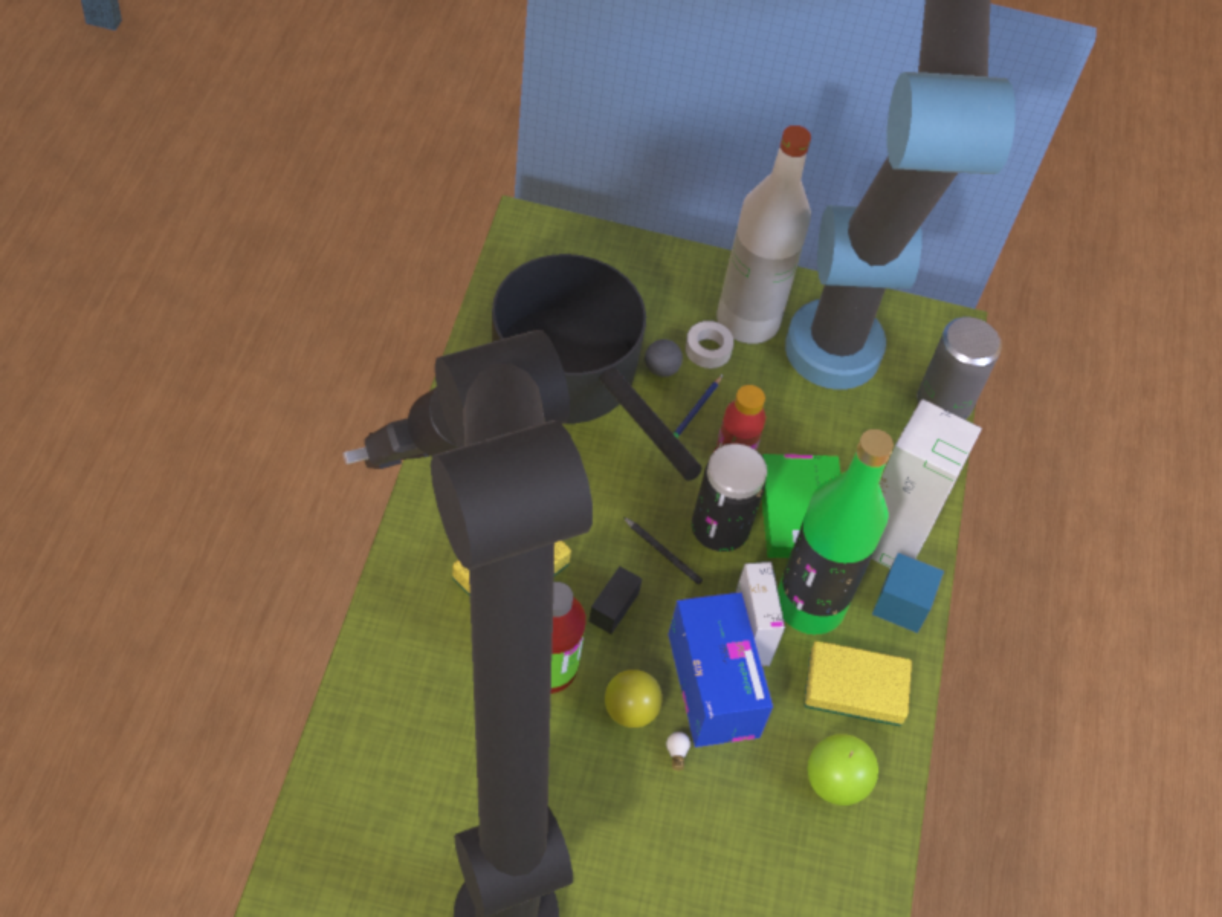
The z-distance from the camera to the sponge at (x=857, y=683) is 1.64 m.
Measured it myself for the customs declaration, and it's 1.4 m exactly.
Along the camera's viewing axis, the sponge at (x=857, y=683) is 1.4 m out.
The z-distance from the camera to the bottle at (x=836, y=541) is 1.32 m.
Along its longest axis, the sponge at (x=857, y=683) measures 0.09 m.
